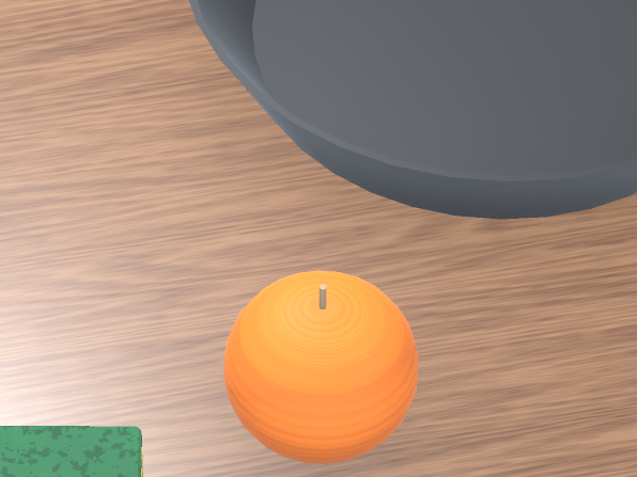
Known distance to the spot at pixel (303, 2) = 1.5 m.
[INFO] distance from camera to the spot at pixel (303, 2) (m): 1.5
